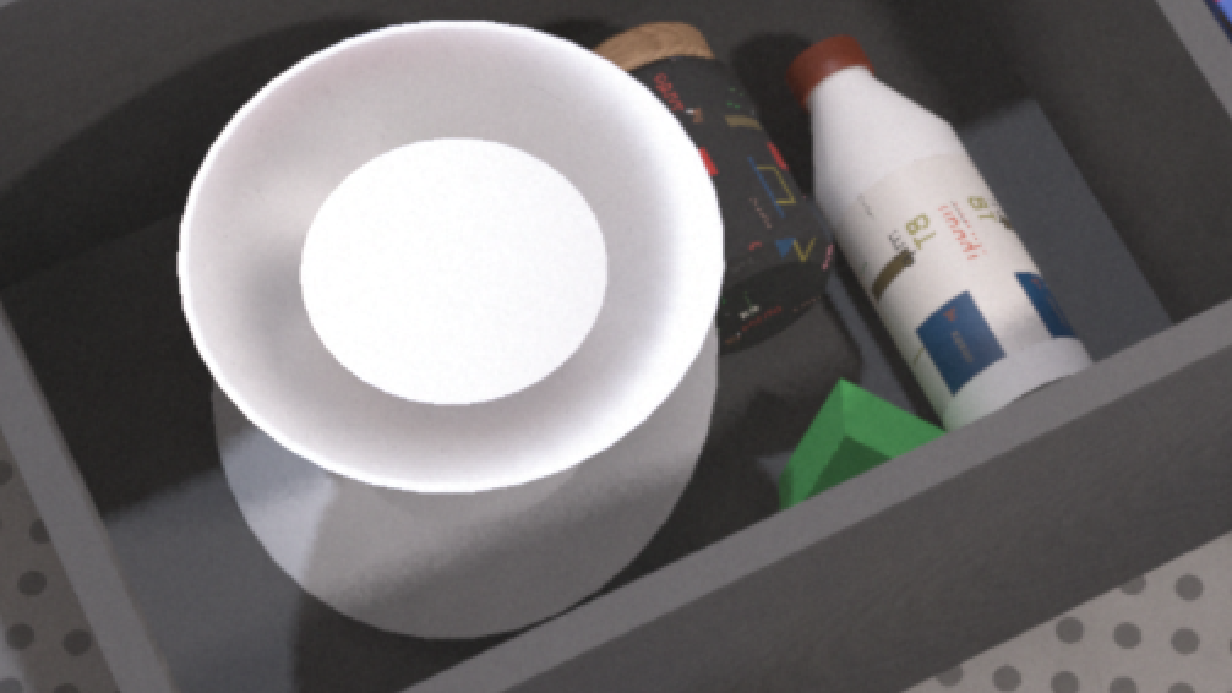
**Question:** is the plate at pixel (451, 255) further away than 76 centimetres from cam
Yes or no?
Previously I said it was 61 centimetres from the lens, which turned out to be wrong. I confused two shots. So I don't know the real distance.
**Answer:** yes

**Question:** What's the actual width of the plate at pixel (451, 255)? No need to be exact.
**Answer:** Somewhere near 17 centimetres.

